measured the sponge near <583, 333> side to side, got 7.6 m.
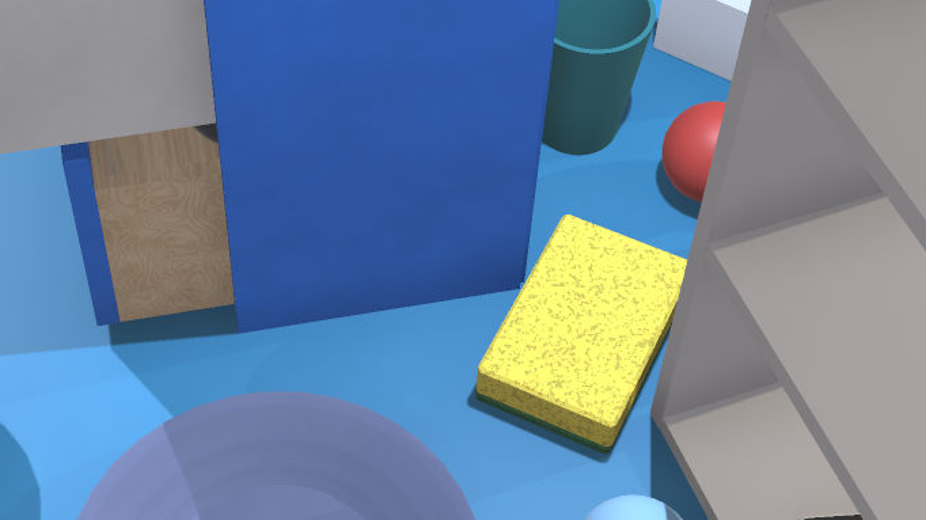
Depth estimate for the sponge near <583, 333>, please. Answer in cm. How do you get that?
7.6 m can't be right, so I'll go by the picture.
Real size ~ 7.6 cm
Edge pixels: (517, 298), (652, 364)
Size in the image = sqrt((652 - 517)**2 + (364 - 298)**2) = 150 px
Focal length ~ 1660 px
Distance = focal length * real size / size in the image = 1660 * 7.6 / 150 = 84.1 cm
